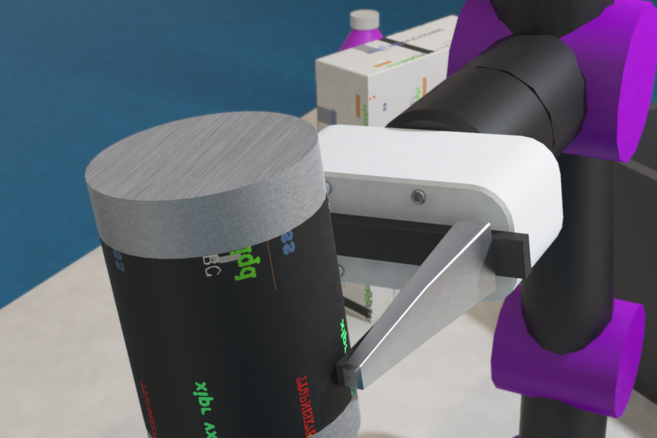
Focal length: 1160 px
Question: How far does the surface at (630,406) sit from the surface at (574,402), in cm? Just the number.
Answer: 19.2

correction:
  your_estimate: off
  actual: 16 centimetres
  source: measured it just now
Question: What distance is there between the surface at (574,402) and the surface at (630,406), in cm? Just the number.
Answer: 16

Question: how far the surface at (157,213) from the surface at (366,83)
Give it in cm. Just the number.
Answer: 50.7

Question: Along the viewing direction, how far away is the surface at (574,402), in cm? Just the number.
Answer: 55.8

